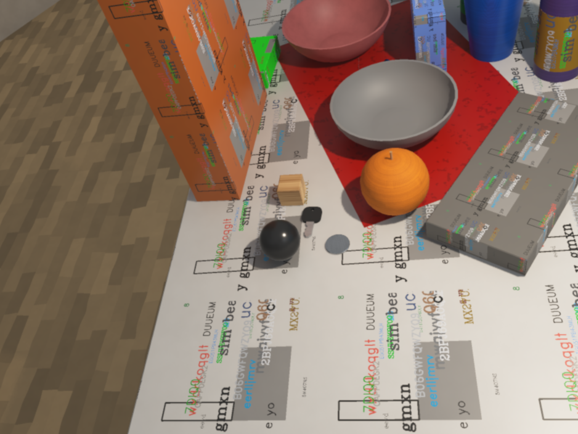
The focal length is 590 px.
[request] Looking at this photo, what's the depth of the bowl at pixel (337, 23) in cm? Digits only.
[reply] 87
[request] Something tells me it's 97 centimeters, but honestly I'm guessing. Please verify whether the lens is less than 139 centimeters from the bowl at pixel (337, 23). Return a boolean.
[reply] true
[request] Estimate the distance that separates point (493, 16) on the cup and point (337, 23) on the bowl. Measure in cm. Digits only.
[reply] 25
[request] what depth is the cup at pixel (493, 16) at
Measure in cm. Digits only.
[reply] 70
